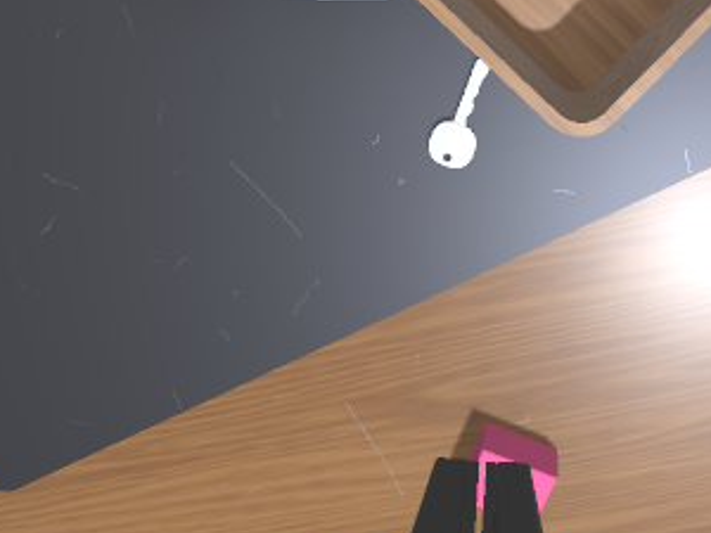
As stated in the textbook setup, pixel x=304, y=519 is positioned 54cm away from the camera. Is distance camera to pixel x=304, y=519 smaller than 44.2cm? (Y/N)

N

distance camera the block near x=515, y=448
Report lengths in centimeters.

47.9cm

